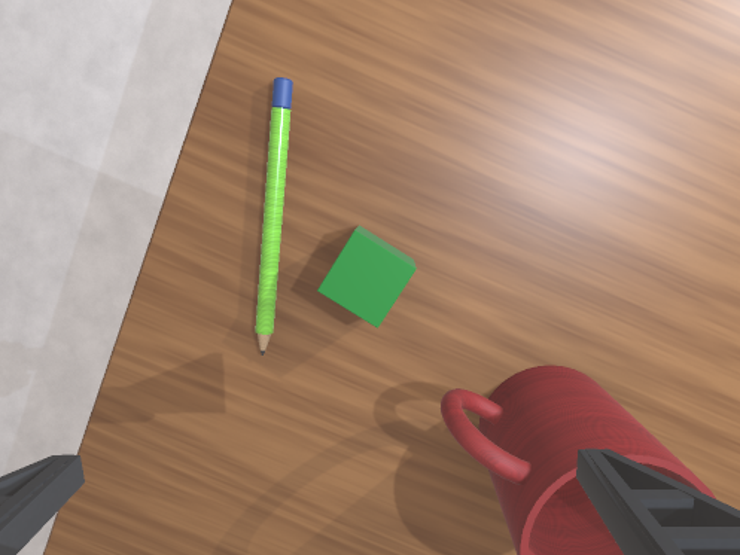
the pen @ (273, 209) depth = 27 cm.
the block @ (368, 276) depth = 24 cm.
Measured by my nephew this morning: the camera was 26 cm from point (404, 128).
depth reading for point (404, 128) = 26 cm.
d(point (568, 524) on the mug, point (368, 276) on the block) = 16 cm.
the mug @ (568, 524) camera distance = 26 cm.
